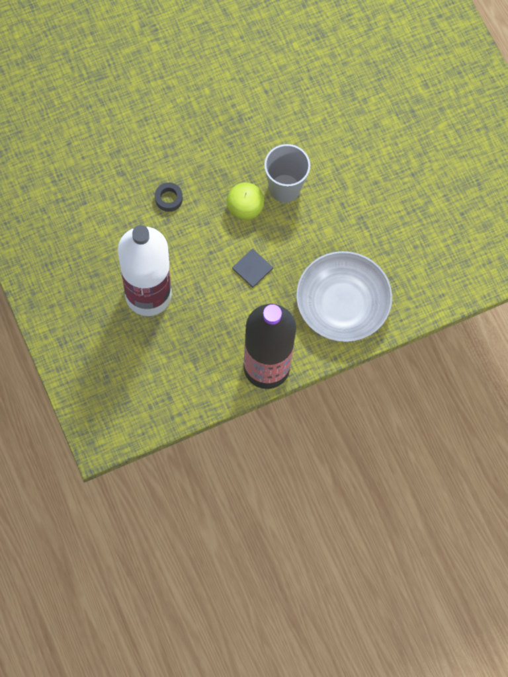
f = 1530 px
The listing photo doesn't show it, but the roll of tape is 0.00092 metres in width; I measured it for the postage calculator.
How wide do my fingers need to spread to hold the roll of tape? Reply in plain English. Roughly 0.05 metres. The 0.00092 metres figure must have the wrong number or unit.
